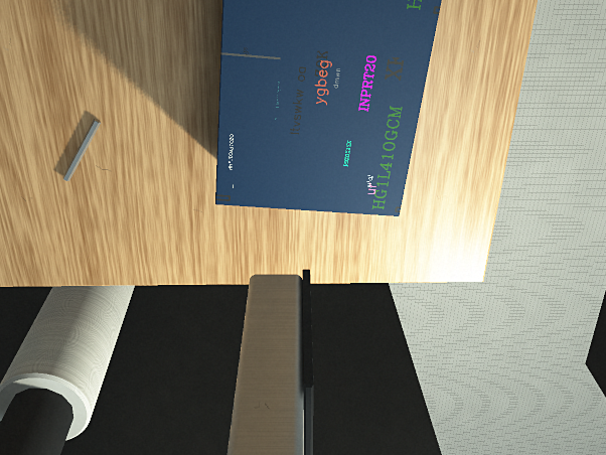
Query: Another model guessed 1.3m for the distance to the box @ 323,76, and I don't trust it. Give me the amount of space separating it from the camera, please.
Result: Relative to the camera, the box @ 323,76 sits at a depth of 0.384m.
